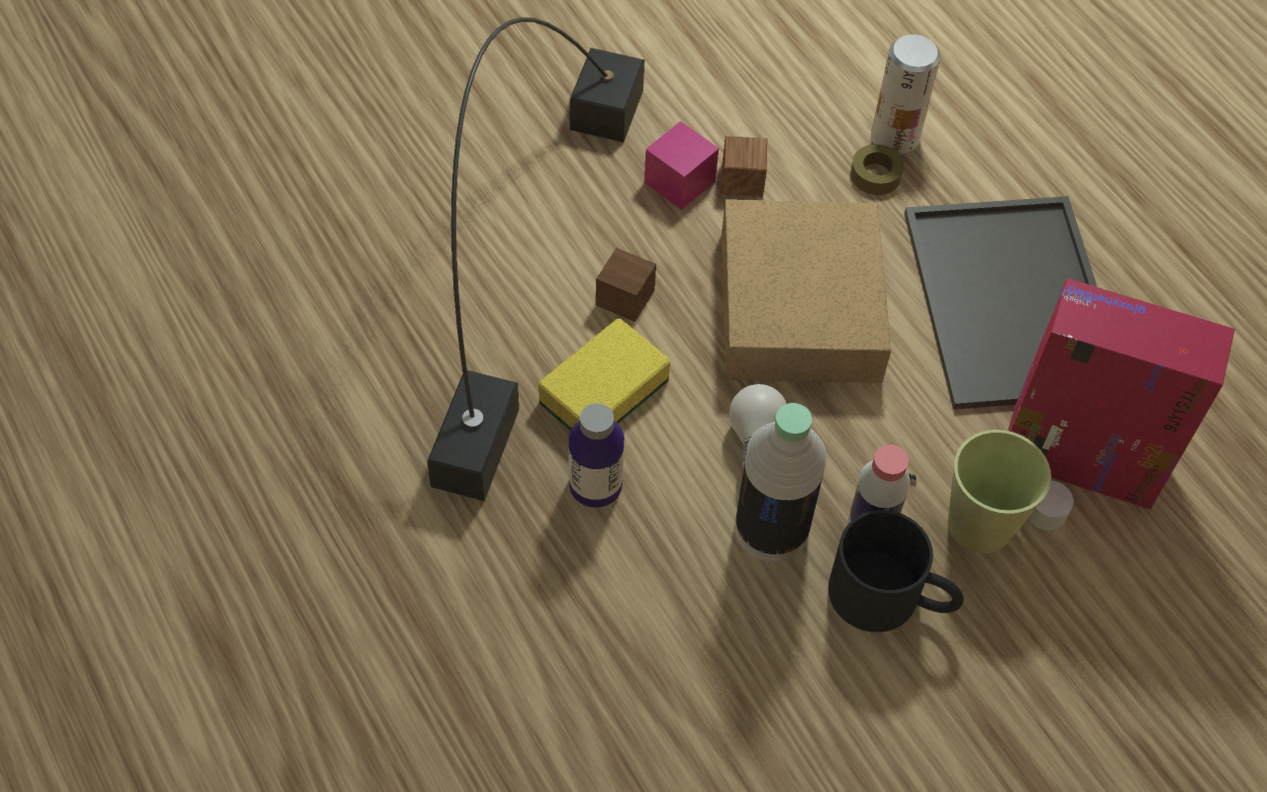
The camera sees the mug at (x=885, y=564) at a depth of 5 ft.
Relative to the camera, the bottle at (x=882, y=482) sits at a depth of 5 ft.
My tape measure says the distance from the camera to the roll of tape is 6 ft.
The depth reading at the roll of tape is 6 ft.
